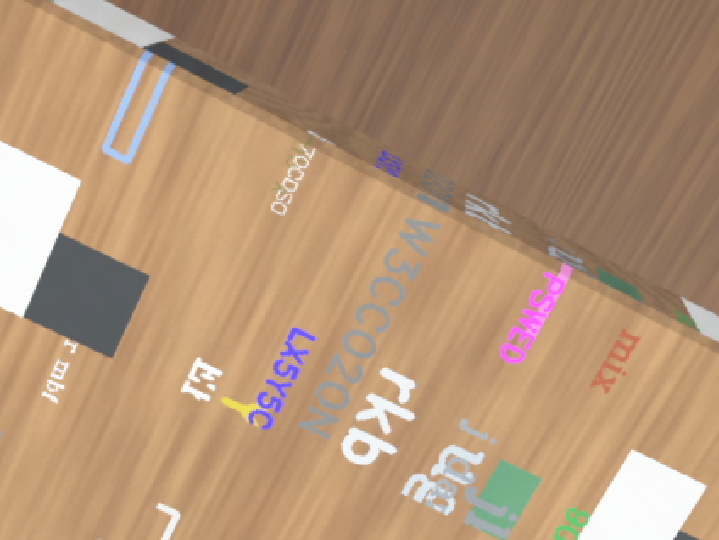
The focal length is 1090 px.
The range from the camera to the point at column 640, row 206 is 34.7 inches.
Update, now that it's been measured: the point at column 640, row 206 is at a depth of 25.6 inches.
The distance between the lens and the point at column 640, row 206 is 25.6 inches.
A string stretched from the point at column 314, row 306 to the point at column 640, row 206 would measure 19.9 inches.
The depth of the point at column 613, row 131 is 25.2 inches.
